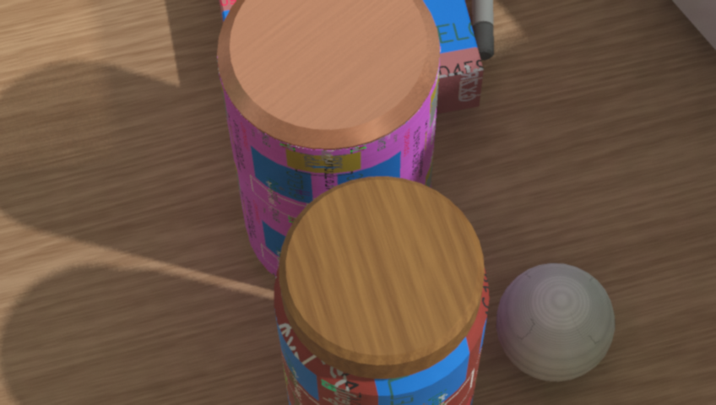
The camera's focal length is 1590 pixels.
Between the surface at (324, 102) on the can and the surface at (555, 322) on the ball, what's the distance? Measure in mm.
approximately 117 mm
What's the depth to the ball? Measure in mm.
approximately 519 mm
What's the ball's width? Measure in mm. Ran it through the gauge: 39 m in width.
About 39 mm, going by the photo. Is 39 m a typo?
